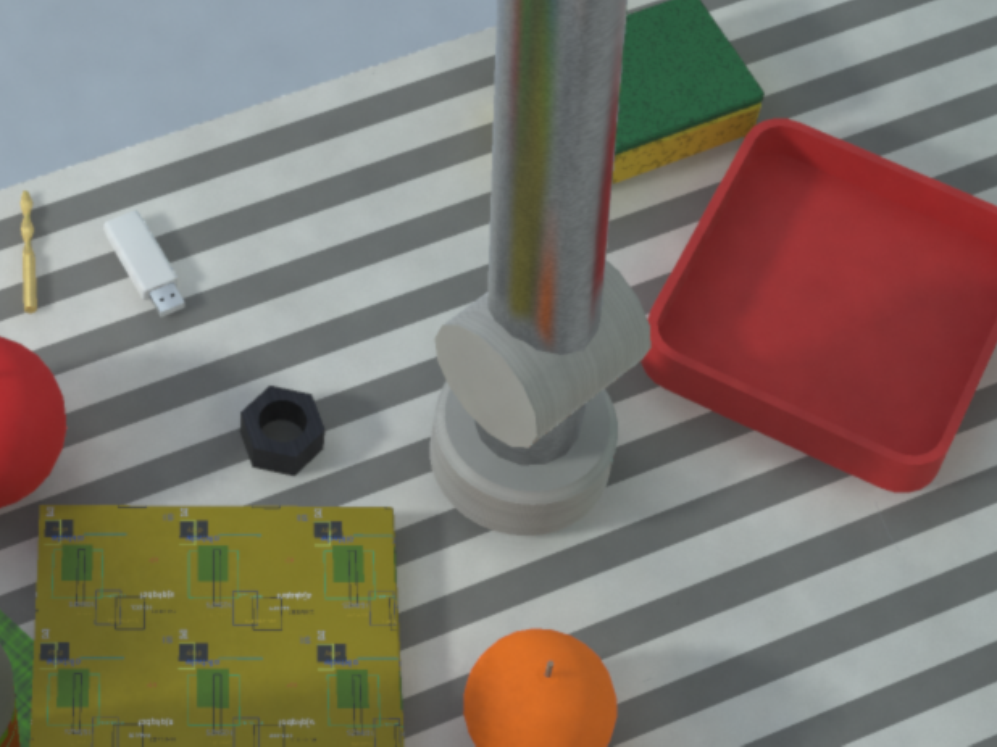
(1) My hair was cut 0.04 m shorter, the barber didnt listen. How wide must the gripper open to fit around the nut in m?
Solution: 0.04 m.
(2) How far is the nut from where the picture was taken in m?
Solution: 1.21 m.
